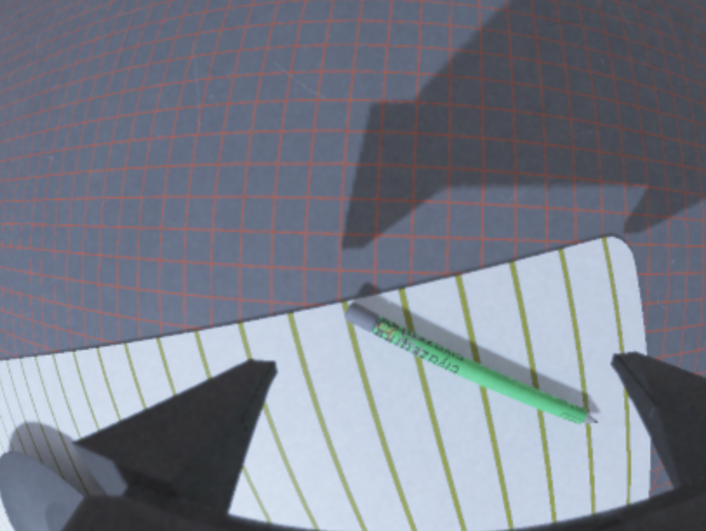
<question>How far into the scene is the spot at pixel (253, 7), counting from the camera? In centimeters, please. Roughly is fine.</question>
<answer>about 14 cm</answer>
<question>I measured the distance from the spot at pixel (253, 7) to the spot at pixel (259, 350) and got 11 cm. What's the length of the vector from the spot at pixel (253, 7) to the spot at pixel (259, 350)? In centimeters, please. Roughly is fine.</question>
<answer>11 cm</answer>
